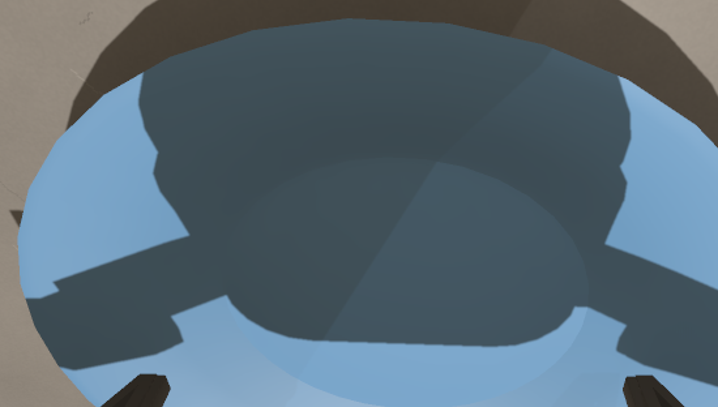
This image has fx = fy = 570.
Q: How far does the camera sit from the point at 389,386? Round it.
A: ~16 centimeters.
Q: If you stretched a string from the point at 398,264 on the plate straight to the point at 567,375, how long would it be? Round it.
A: ~6 centimeters.
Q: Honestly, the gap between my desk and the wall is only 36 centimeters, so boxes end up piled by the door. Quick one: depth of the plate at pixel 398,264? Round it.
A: ~13 centimeters.
